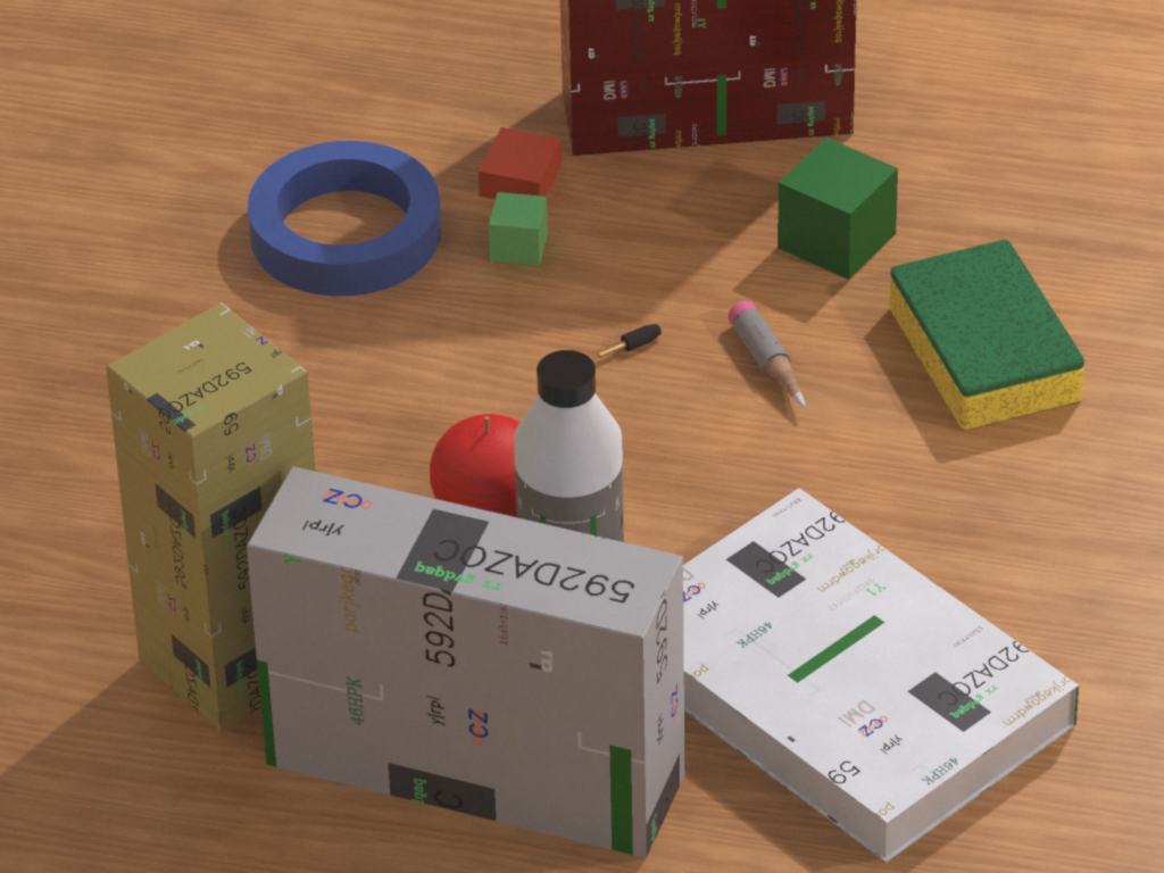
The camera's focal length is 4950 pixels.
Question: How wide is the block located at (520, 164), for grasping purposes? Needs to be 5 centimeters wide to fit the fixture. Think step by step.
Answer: Distance: about 284.9 cm
Edges: (484, 160), (556, 174)
Size in the image = sqrt((556 - 484)^2 + (174 - 160)^2) = 73 px
Actual size = distance * size in the image / focal length = 284.9 * 73 / 4950 = 4.2 cm
